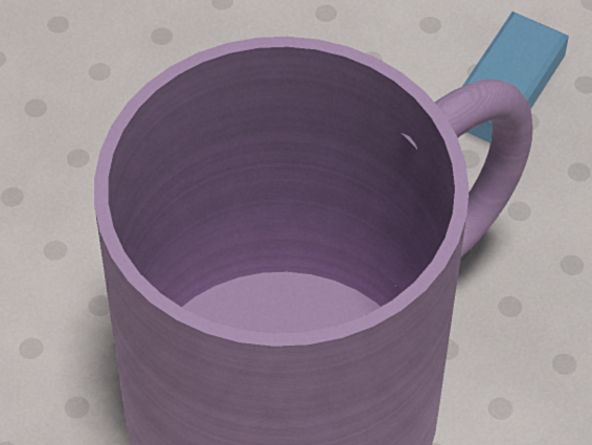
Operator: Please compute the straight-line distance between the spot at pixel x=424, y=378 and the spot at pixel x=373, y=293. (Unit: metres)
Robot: around 0.072 m
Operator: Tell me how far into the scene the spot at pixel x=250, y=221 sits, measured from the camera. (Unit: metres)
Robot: around 0.499 m
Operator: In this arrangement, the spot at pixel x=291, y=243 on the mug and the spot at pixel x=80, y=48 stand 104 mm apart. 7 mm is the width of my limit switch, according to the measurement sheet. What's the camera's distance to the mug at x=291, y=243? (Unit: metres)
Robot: around 0.52 m
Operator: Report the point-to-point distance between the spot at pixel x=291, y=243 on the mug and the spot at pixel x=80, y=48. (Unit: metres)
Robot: 0.104 m
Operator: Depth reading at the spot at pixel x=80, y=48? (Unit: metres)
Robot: around 0.579 m
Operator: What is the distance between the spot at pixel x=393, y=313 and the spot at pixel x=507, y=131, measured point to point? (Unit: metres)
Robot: around 0.086 m
